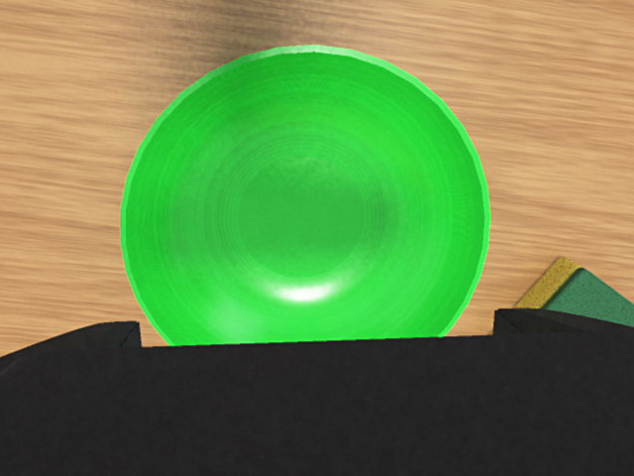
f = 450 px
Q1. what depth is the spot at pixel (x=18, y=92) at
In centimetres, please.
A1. 25.5 cm.

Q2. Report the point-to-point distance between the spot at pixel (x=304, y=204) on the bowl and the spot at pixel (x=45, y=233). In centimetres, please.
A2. 16.8 cm.

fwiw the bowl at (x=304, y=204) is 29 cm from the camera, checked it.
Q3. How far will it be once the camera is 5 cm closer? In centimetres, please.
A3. 24 cm.

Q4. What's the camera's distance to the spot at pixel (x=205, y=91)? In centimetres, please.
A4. 22.6 cm.

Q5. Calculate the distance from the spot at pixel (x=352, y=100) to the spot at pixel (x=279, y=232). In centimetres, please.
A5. 9.3 cm.

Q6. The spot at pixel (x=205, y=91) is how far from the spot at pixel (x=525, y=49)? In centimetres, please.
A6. 19 cm.

